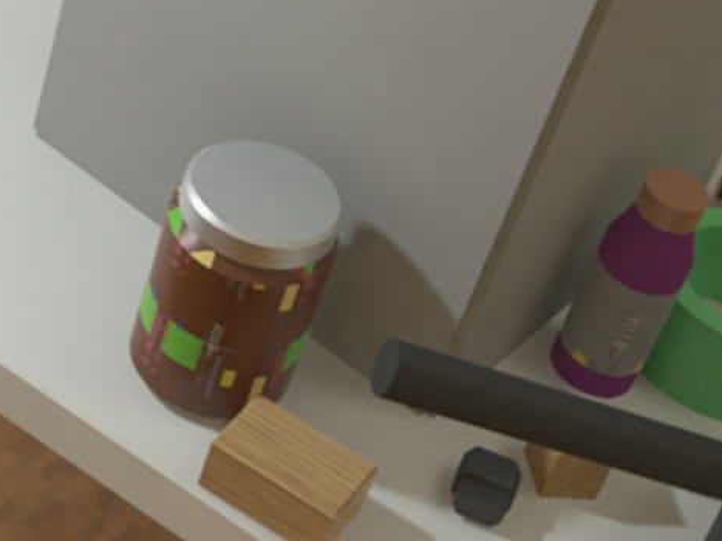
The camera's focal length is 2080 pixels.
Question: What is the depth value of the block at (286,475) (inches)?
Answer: about 32.9 inches

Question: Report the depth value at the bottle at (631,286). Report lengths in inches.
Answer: about 36.4 inches

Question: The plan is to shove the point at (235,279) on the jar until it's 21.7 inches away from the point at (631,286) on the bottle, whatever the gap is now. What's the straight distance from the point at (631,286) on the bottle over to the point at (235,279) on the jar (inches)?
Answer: about 7.7 inches

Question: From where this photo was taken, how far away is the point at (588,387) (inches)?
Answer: about 38 inches

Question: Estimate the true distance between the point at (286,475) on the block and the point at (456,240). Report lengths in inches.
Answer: about 4.8 inches

